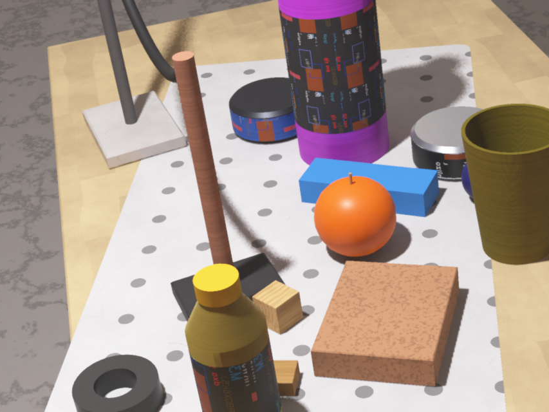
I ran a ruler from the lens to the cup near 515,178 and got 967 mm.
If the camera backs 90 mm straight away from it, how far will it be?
1057 mm
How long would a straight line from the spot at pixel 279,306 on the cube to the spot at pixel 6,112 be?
roughly 2153 mm
